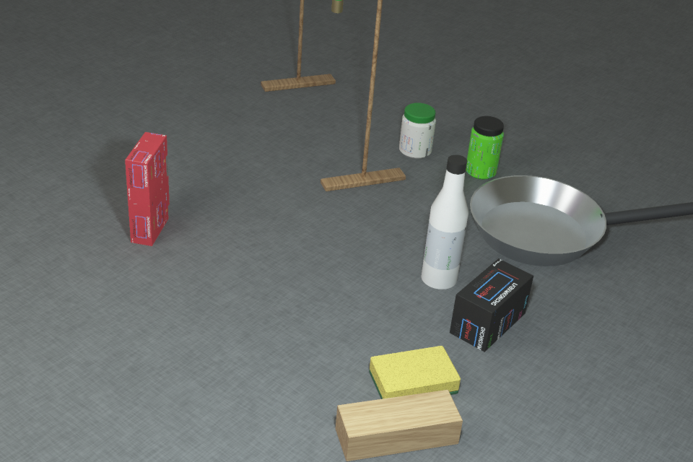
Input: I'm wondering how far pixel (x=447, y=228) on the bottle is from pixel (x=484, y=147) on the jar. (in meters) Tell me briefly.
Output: Close to 0.35 m.
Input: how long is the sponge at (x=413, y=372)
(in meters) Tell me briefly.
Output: I make the sponge at (x=413, y=372) about 0.12 m.
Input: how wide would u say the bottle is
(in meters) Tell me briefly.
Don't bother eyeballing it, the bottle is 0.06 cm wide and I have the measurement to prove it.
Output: It looks closer to 0.06 m, so I'd double-check that 0.06 cm.
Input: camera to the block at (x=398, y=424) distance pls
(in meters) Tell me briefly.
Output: 1.35 m from the camera.
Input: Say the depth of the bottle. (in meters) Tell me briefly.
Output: Around 1.6 m.
